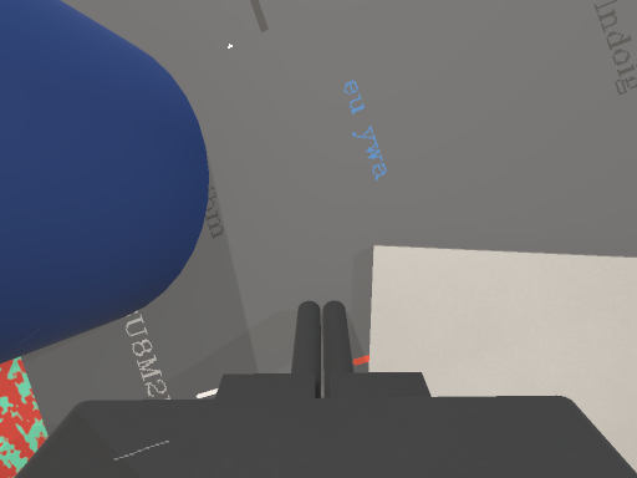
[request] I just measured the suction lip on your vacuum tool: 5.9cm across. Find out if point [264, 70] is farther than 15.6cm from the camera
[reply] no
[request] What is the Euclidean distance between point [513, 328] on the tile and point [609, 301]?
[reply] 2.2cm
